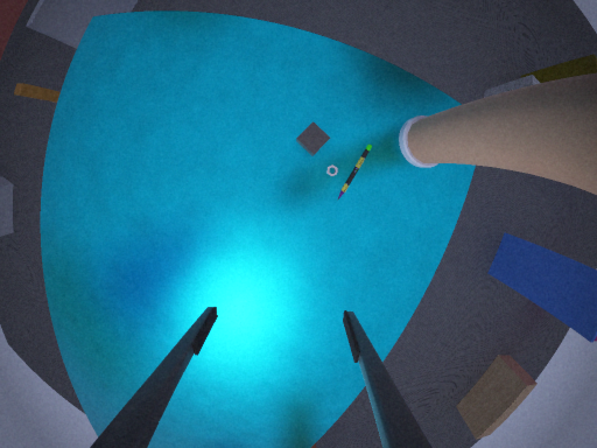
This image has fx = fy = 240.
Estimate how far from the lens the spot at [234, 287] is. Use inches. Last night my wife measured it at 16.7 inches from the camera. 16.7 inches.
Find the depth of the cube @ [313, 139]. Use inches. 13.3 inches.
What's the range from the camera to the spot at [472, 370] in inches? 66.6 inches.
